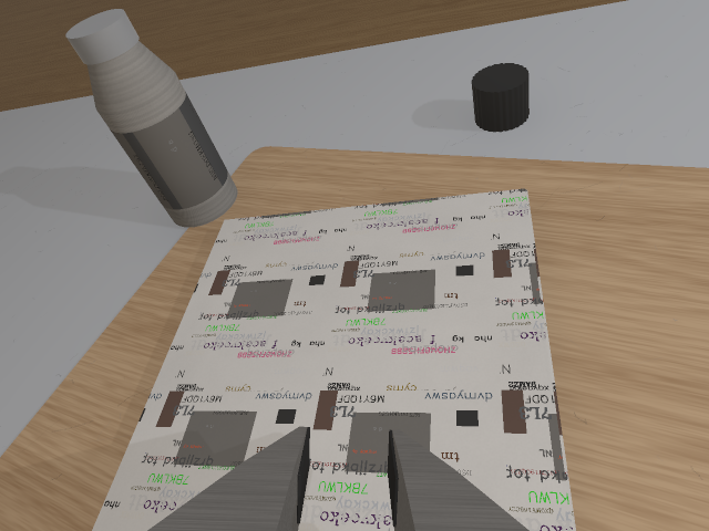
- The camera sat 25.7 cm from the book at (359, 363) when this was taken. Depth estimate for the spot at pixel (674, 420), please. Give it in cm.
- 21.6 cm
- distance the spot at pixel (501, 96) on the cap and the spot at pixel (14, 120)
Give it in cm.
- 61.4 cm
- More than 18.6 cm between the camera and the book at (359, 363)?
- yes
